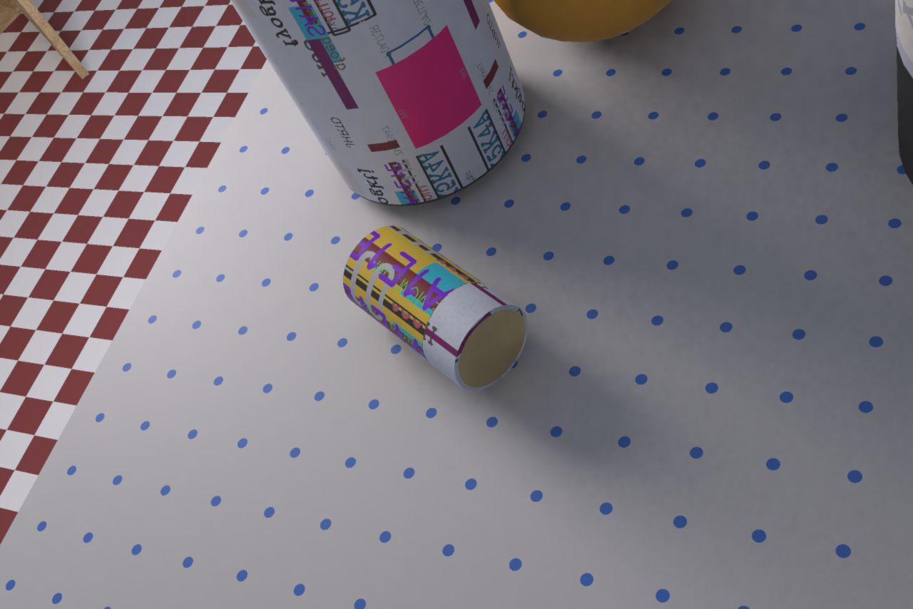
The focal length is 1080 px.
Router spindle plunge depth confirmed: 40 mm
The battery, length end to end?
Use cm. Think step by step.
Depth ≈ 29.8 cm
Edges: (356, 246), (513, 364)
Size in the image = √((513 − 356)² + (364 − 246)²) = 196 px
Physical size = depth × size in the image ÷ focal length = 29.8 × 196 ÷ 1080 = 5.4 cm
